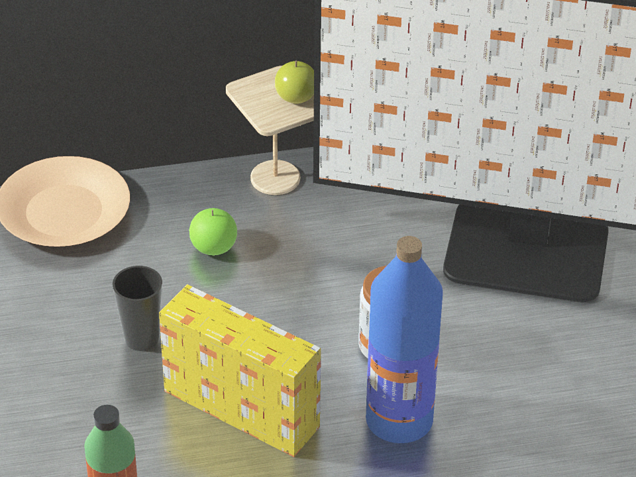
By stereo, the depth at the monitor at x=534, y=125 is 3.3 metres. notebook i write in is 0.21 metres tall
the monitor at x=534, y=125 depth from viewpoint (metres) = 3.3
